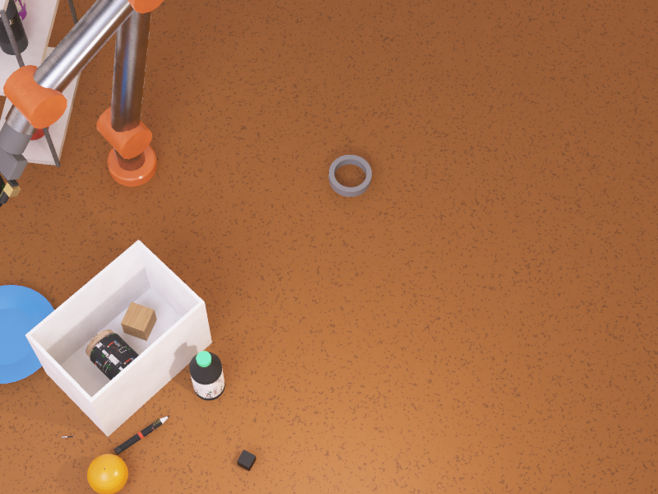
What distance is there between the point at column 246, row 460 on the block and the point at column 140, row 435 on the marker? 0.23 meters
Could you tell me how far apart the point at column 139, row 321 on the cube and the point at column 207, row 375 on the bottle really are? 0.23 meters
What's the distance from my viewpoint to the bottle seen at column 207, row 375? 2.42 meters
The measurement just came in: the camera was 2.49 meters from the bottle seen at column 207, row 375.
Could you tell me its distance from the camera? 2.49 meters
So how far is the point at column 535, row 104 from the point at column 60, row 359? 1.32 meters
